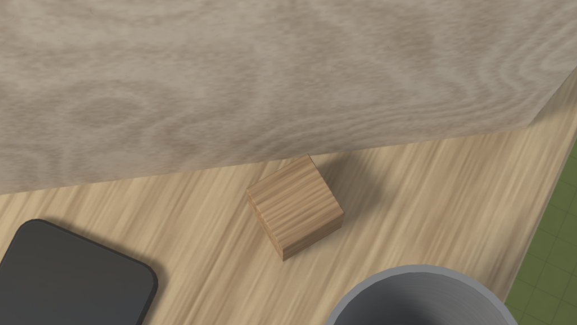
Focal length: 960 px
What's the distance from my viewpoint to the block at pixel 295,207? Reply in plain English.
The block at pixel 295,207 has a depth from the camera of 42.7 centimeters.
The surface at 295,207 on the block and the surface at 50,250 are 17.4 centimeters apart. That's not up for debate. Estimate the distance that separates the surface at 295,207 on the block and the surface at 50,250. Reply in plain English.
The distance from the surface at 295,207 on the block to the surface at 50,250 is 17.4 centimeters.
